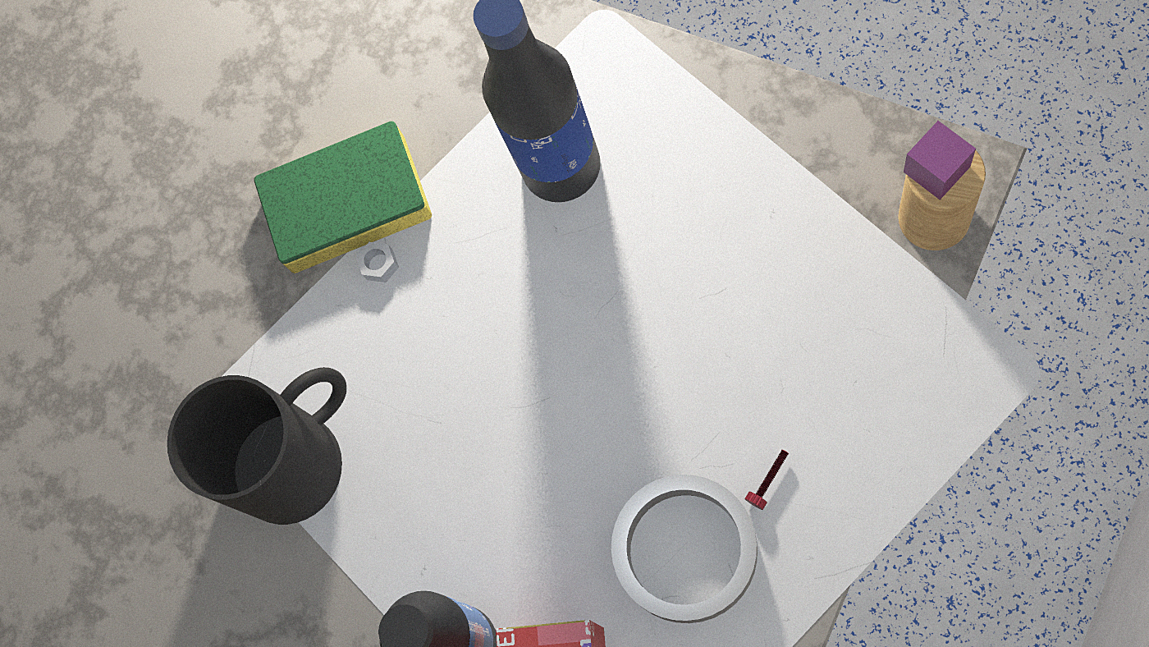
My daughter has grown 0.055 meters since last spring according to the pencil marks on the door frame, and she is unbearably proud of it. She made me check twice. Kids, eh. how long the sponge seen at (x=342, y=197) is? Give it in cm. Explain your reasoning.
Depth: about 103.0 cm
Endpoints: (268, 227), (414, 168)
Span in the image = sqrt((414 - 268)^2 + (227 - 168)^2) = 157 px
Focal length: about 1400 px
Actual span = depth * span in the image / focal length = 103.0 * 157 / 1400 = 11.6 cm
